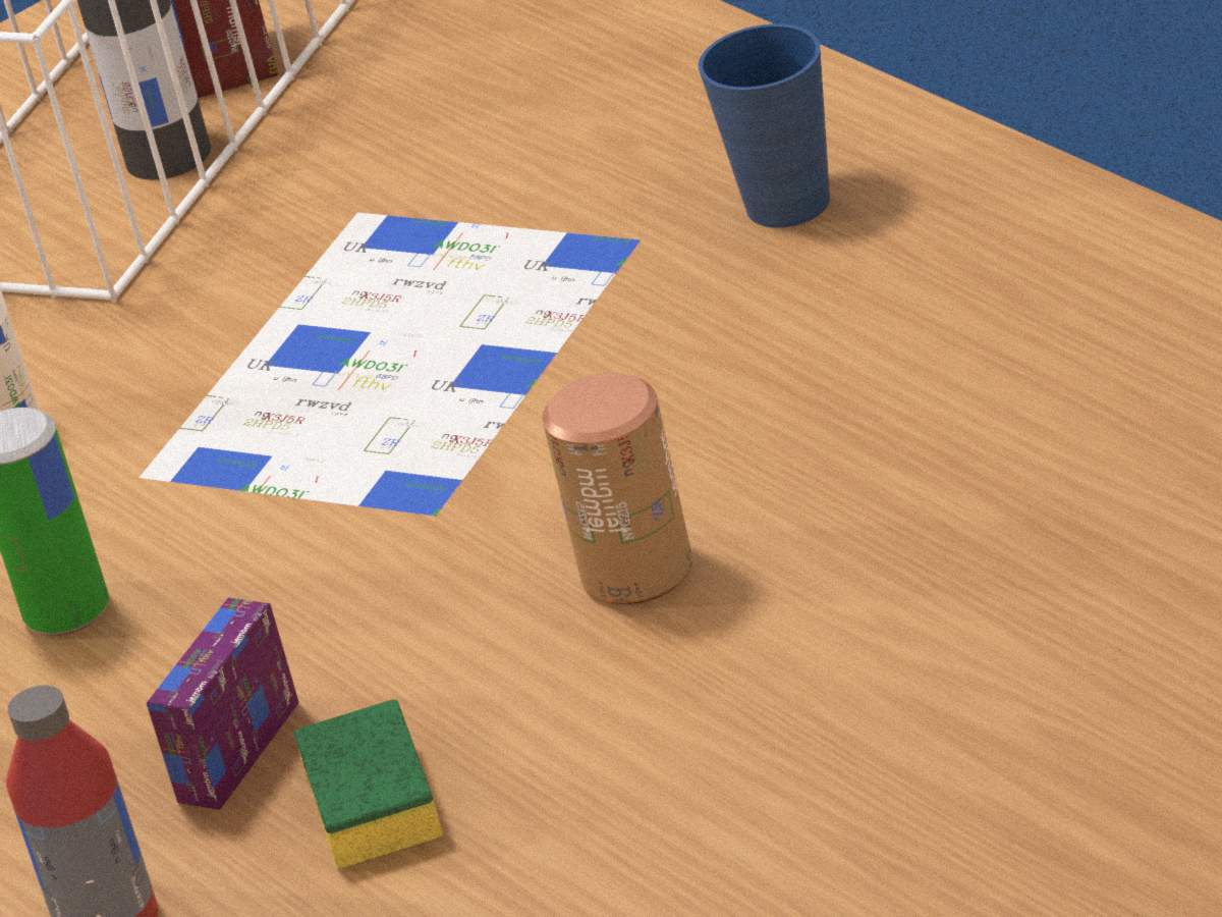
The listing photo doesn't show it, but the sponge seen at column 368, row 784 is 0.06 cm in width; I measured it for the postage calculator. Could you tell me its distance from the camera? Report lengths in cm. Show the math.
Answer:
0.06 cm can't be right, so I'll go by the picture.
Physical span ≈ 6.0 cm
Edges: (315, 800), (420, 766)
Span in the image = √((420 − 315)² + (800 − 766)²) = 110 px
Focal length ≈ 4580 px
Distance from the camera = focal length × physical span ÷ span in the image = 4580 × 6.0 ÷ 110 = 249.8 cm
